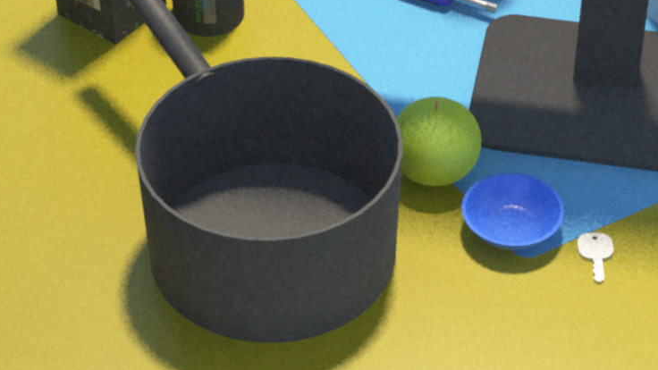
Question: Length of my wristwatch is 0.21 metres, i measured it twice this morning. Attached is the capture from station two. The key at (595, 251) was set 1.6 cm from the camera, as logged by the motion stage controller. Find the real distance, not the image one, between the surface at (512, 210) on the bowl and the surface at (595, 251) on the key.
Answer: approx. 0.08 metres

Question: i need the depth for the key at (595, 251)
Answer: It looks closer to 1.61 metres, so I'd double-check that 1.6 cm.

